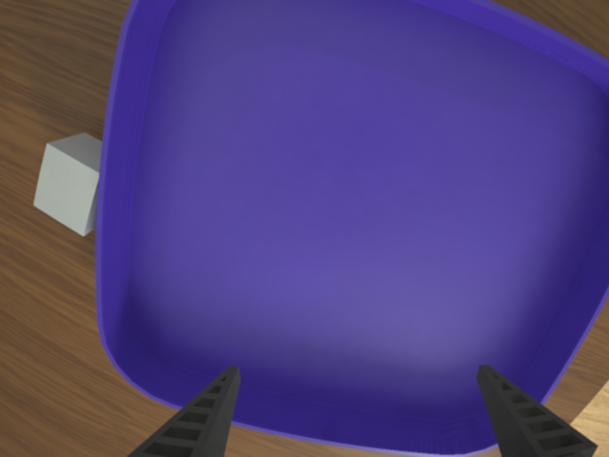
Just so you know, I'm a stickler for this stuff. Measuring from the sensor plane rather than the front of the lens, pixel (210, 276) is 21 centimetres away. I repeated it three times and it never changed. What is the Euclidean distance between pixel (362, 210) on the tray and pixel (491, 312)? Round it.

It comes to 10 centimetres.

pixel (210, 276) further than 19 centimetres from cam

yes

